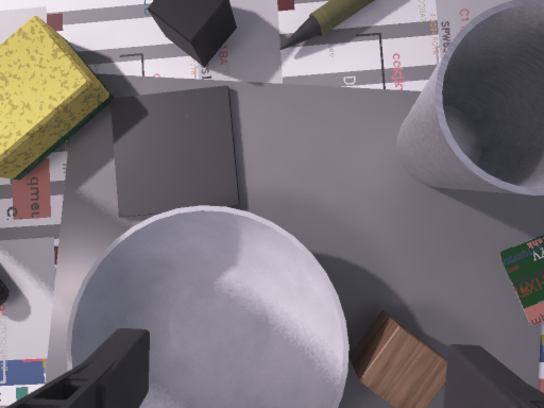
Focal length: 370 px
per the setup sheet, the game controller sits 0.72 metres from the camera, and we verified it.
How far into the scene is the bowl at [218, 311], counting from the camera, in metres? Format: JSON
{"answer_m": 0.255}
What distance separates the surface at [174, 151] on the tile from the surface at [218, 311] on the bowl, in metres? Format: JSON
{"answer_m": 0.117}
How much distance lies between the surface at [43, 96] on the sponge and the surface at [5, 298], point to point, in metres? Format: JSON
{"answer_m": 0.145}
